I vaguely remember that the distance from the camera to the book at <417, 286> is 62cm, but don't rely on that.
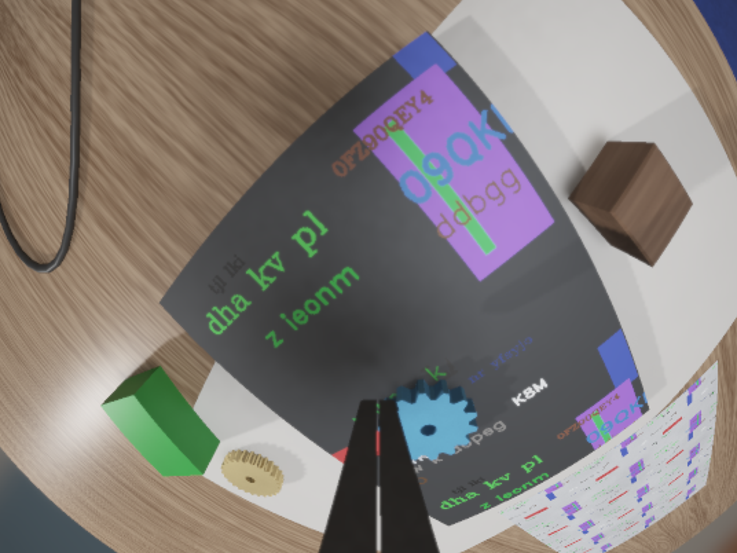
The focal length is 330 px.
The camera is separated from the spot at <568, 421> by 15cm.
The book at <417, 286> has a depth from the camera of 13cm.
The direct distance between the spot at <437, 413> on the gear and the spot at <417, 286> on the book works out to 6cm.
